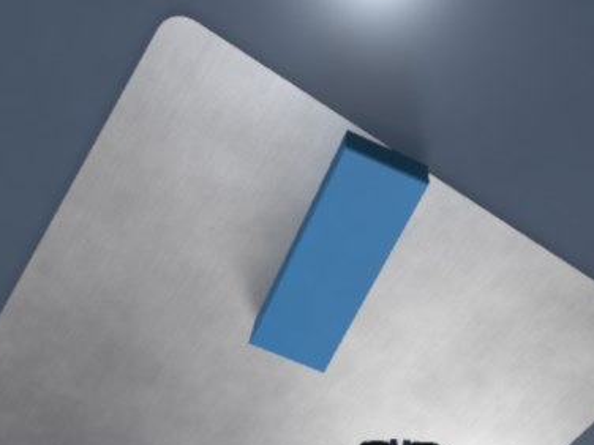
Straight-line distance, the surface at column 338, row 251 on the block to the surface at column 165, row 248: 8.3 cm.
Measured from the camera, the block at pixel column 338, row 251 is 31.5 cm away.
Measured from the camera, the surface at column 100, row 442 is 40.5 cm away.
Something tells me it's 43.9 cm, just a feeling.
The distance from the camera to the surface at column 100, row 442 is 40.5 cm.
